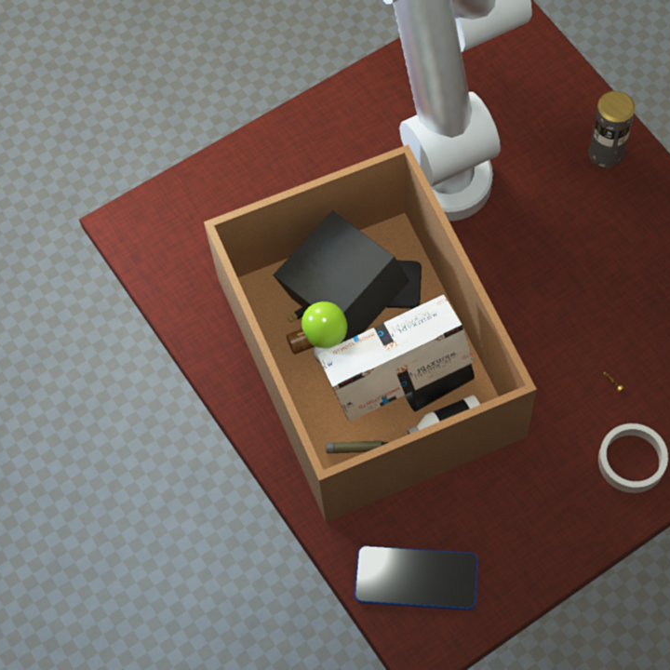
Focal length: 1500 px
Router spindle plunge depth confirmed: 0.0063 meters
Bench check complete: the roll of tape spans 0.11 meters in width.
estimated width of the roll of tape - 0.11 meters.
